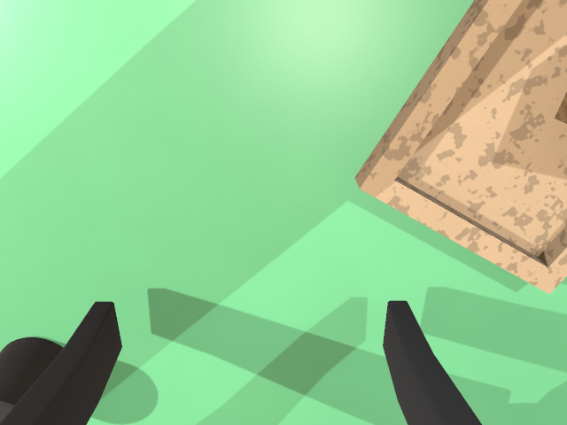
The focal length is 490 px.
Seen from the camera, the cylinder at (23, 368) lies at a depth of 171 millimeters.
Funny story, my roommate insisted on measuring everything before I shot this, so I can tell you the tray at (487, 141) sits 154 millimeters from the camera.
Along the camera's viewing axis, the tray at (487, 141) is 154 millimeters out.
